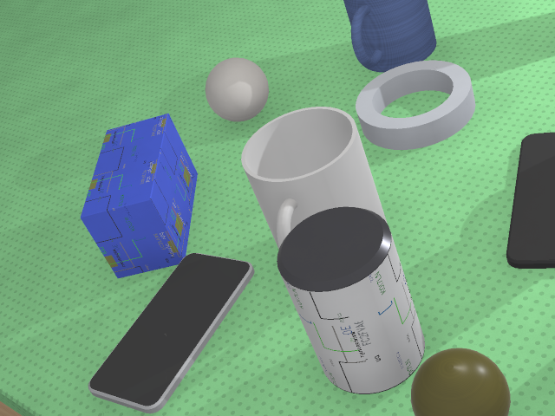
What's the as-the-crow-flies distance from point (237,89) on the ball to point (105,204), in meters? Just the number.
0.204
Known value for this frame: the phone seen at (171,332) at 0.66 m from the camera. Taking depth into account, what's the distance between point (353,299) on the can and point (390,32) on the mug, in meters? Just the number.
0.409
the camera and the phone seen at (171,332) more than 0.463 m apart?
Yes
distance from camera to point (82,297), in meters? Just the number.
0.743
